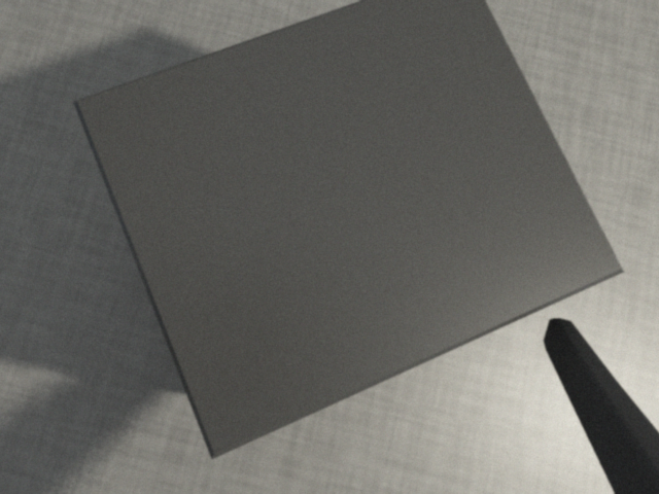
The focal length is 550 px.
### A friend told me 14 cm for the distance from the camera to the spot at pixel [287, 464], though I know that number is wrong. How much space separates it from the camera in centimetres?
The depth is 16.2 cm.

